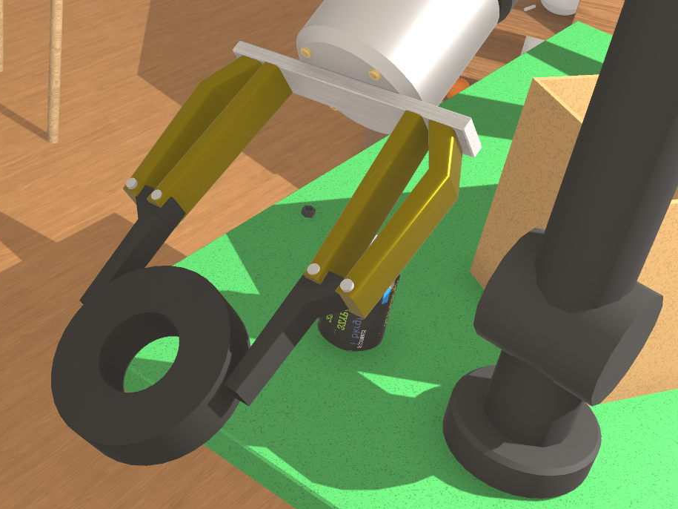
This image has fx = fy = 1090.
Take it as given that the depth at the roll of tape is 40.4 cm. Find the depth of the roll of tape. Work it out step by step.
Depth ≈ 40.4 cm, as given
There's nothing to calculate: the depth is 40.4 cm.
